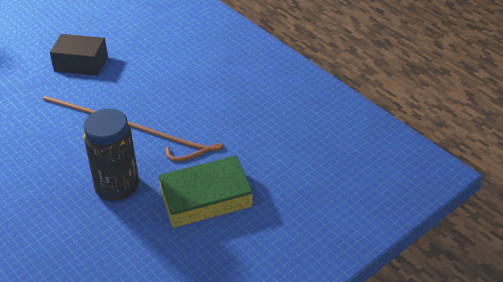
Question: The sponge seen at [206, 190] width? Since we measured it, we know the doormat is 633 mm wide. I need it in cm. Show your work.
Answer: Distance ≈ 118.1 cm
Edge pixels: (199, 164), (213, 216)
Span in the image = sqrt((213 - 199)^2 + (216 - 164)^2) = 54 px
Focal length ≈ 890 px
Actual span = distance * span in the image / focal length = 118.1 * 54 / 890 = 7.2 cm
